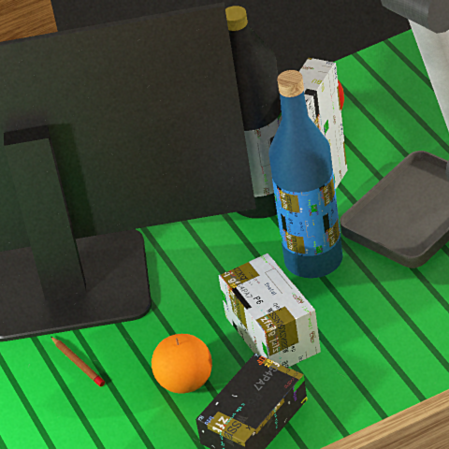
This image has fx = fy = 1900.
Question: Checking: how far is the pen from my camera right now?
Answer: 2.4 meters

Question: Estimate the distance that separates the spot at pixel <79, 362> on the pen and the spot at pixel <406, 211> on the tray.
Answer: 0.48 meters

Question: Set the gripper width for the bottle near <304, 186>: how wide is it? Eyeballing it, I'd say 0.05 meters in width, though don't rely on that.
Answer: 0.07 meters

